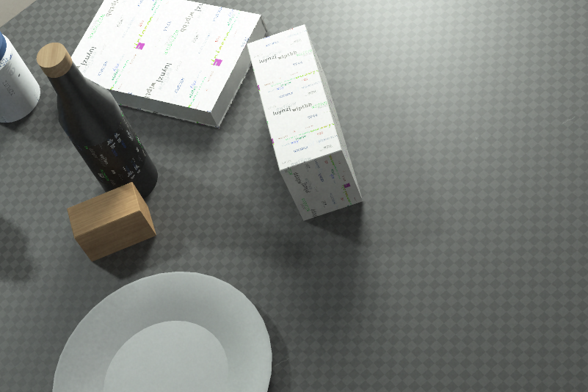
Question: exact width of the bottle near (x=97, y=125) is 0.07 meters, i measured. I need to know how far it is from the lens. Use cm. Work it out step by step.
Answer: Physical span ≈ 7.0 cm, as given
Endpoints: (70, 138), (118, 106)
Span in the image = √((118 - 70)² + (138 - 106)²) = 58 px
Focal length ≈ 1490 px
Distance = focal length × physical span / span in the image = 1490 × 7.0 / 58 = 179.8 cm
